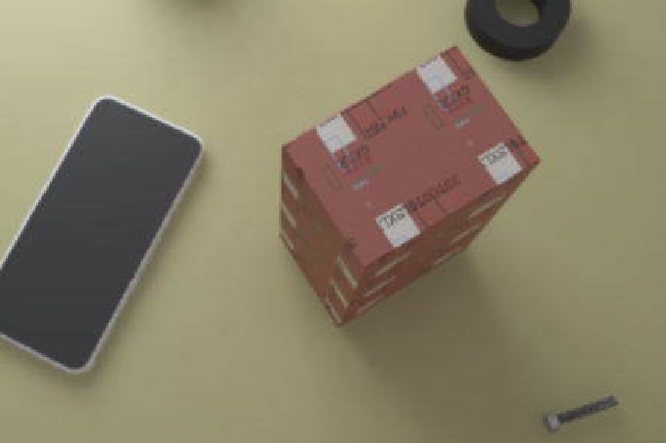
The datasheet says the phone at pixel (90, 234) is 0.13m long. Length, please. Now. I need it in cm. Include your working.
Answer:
Physical size = 13.0 cm (as stated)
So the length is 13.0 cm.
